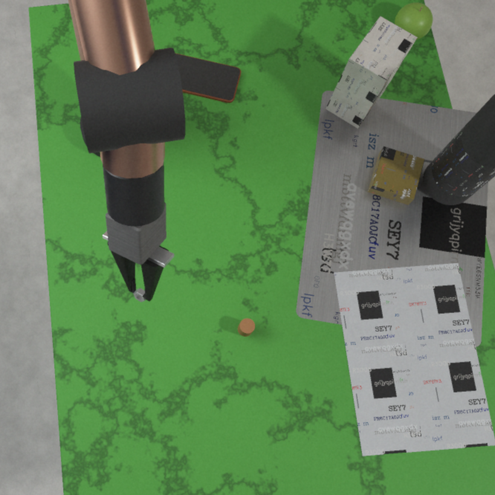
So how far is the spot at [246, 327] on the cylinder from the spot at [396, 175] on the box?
37.2 centimetres.

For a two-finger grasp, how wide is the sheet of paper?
20.9 centimetres.

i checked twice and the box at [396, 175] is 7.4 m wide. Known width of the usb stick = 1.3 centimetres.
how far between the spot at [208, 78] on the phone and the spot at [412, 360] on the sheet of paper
60.3 centimetres.

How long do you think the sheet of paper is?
29.5 centimetres.

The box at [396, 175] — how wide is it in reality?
Roughly 7.4 centimetres. The 7.4 m figure must have the wrong number or unit.

